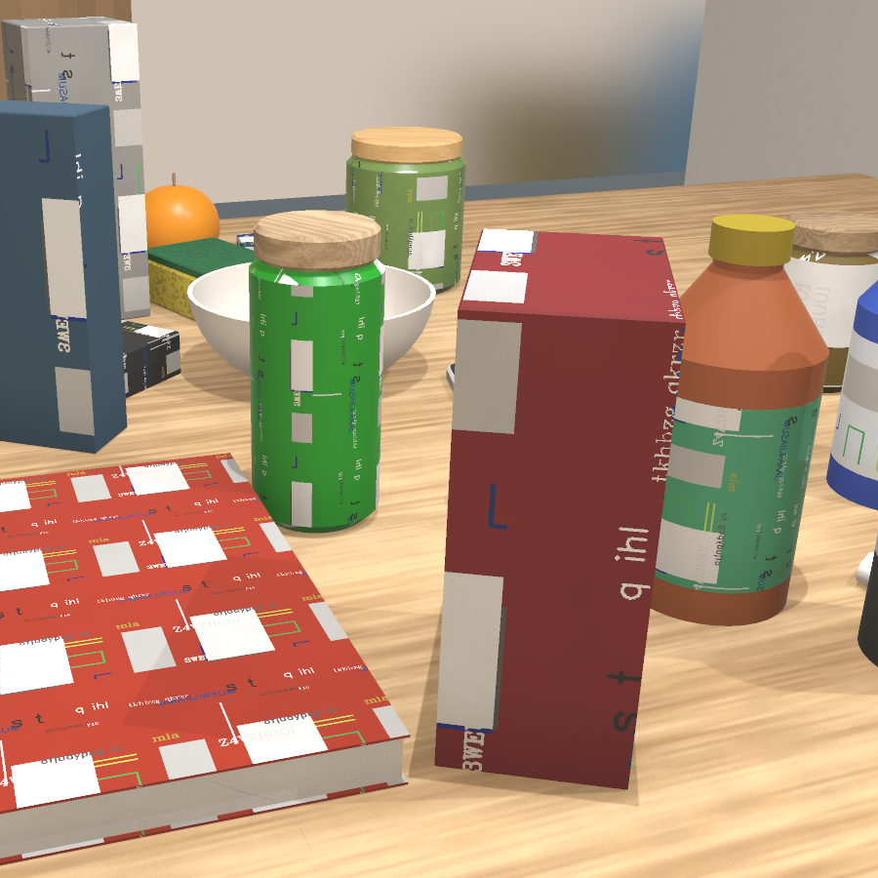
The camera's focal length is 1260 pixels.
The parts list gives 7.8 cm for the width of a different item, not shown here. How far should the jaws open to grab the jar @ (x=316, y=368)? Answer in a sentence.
The physical width of the jar @ (x=316, y=368) comes out to 5.9 cm.
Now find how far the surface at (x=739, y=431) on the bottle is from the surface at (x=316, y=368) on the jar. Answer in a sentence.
The direct distance between the surface at (x=316, y=368) on the jar and the surface at (x=739, y=431) on the bottle works out to 17.5 cm.
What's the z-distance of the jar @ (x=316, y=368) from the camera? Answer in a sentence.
The camera sees the jar @ (x=316, y=368) at a depth of 54.1 cm.
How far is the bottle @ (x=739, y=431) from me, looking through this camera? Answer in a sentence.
Seen from the camera, the bottle @ (x=739, y=431) lies at a depth of 47.2 cm.
